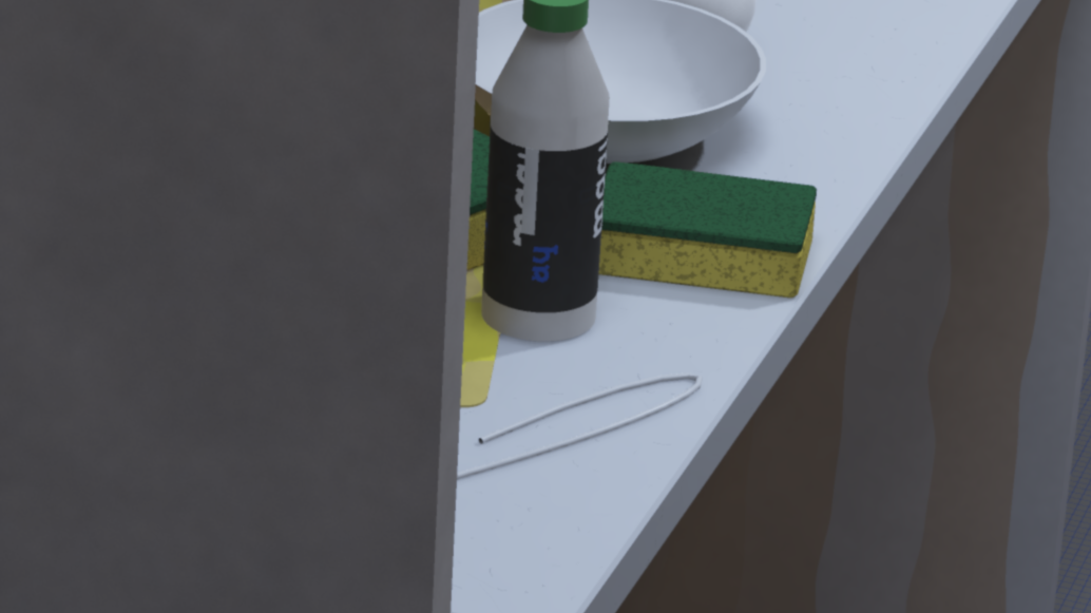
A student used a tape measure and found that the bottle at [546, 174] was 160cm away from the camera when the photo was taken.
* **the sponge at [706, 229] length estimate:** 8cm
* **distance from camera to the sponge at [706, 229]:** 167cm
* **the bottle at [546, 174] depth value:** 160cm
